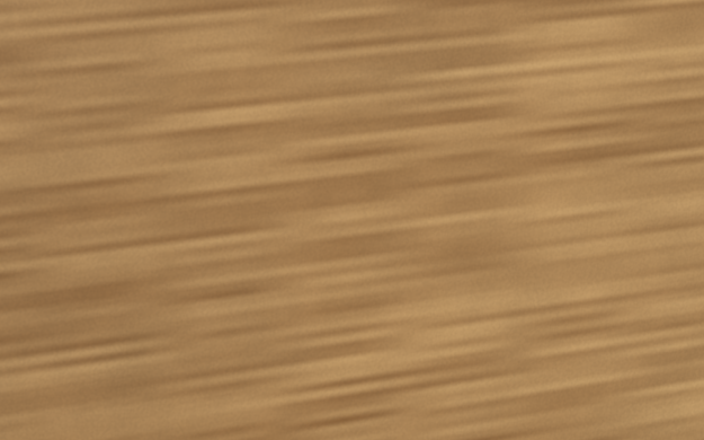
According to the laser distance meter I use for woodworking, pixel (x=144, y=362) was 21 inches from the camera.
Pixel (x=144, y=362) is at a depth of 21 inches.
